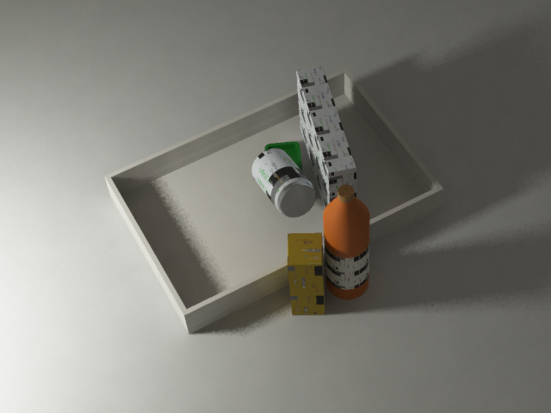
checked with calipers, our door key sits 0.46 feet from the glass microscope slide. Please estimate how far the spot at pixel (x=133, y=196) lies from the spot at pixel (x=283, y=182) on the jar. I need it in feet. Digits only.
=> 1.2
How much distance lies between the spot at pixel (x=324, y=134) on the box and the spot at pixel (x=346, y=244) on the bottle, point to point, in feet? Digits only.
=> 0.9
